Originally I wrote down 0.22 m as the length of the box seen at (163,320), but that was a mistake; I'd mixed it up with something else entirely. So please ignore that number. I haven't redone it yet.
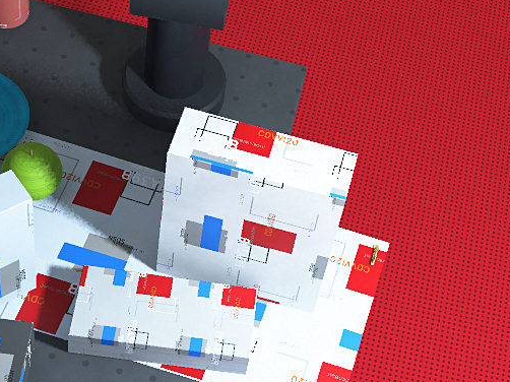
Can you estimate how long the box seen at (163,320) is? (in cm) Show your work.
Depth ≈ 137.9 cm
Opposite edges: (74, 308), (252, 331)
Apparent span = √((252 - 74)² + (331 - 308)²) = 179 px
Focal length ≈ 1330 px
Actual span = depth · apparent span / focal length = 137.9 · 179 / 1330 = 18.6 cm
